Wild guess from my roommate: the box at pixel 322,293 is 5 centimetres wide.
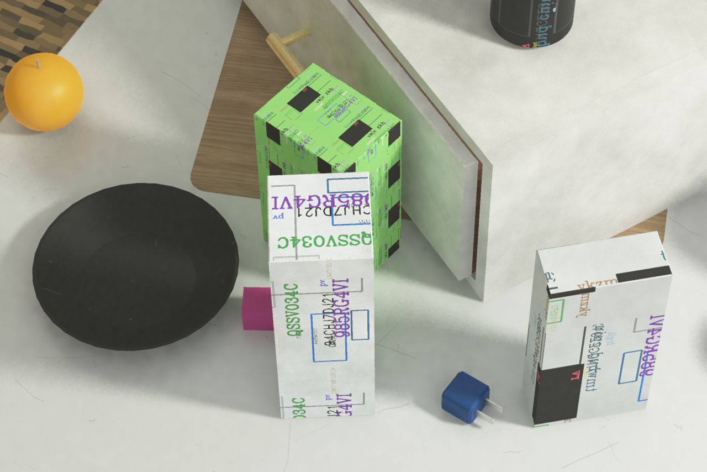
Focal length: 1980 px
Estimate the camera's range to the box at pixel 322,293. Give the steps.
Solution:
True size ~ 7.3 cm
Edges: (271, 297), (373, 293)
Size in the image = sqrt((373 - 271)**2 + (297 - 293)**2) = 102 px
Depth = focal length * true size / size in the image = 1980 * 7.3 / 102 = 141.7 cm
